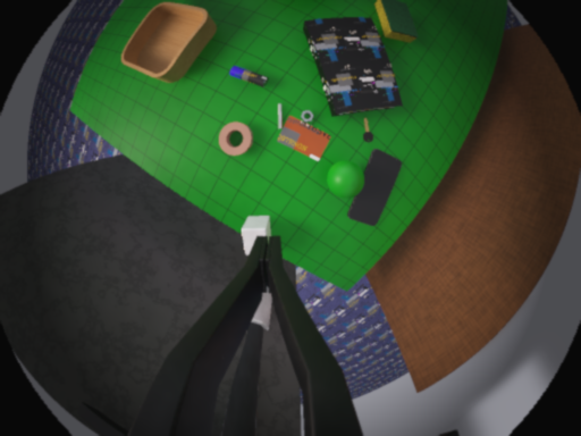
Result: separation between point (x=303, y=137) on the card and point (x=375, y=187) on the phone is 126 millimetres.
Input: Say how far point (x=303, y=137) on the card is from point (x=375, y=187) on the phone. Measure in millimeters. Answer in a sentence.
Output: The Euclidean distance from point (x=303, y=137) on the card to point (x=375, y=187) on the phone measures 126 millimetres.
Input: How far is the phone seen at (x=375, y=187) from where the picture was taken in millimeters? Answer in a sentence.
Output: The distance from the camera to the phone seen at (x=375, y=187) is 262 millimetres.
